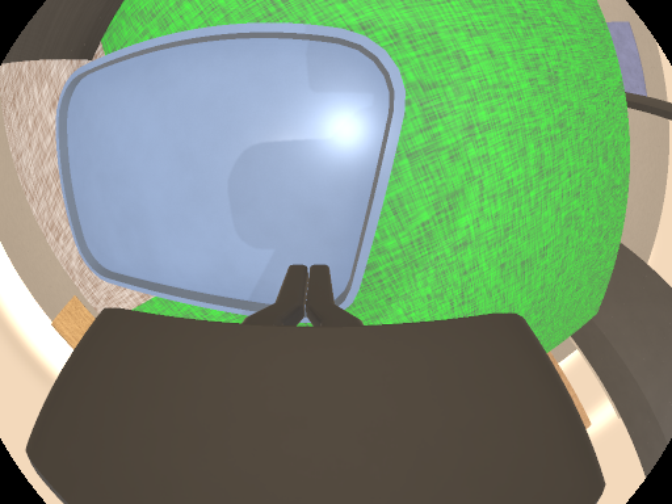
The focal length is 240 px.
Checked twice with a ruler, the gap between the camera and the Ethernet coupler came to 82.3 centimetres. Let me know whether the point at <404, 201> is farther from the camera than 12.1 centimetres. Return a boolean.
true
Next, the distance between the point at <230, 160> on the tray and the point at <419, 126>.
approximately 11.4 centimetres
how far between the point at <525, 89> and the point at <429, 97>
approximately 8.2 centimetres
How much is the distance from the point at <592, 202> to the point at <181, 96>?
approximately 37.1 centimetres
